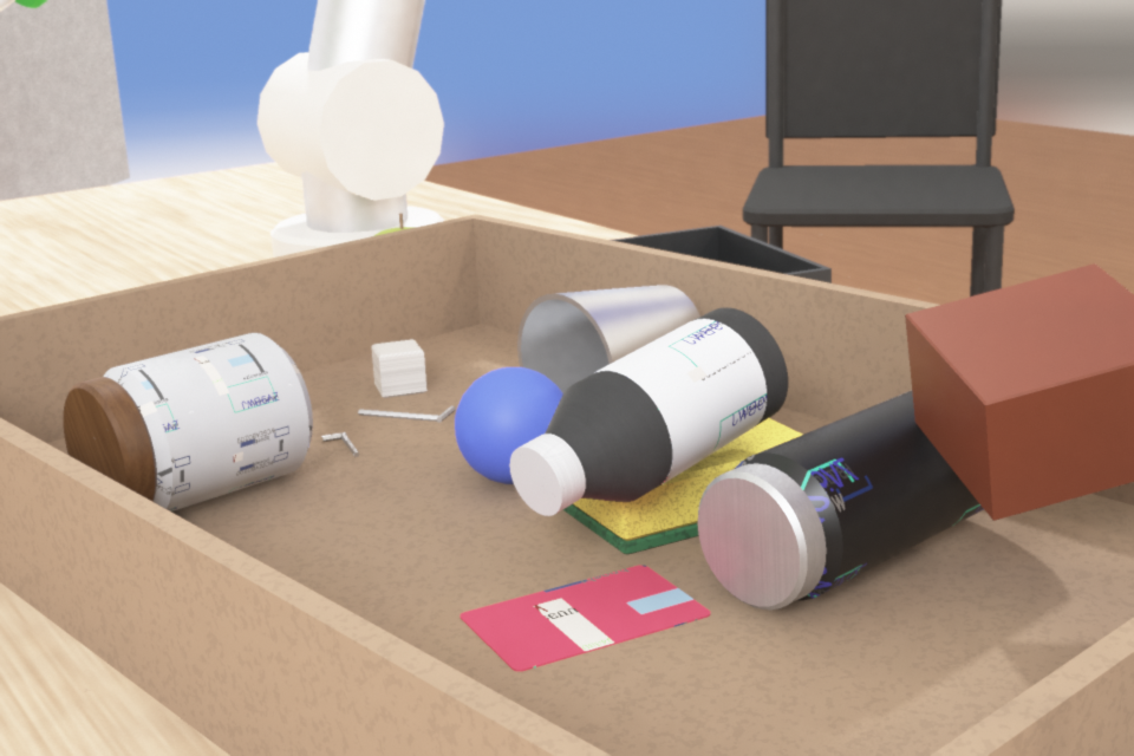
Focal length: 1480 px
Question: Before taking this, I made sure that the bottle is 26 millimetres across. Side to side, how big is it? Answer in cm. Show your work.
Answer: Physical span = 2.6 cm (your figure)
There's nothing to calculate: the width is 2.6 cm.
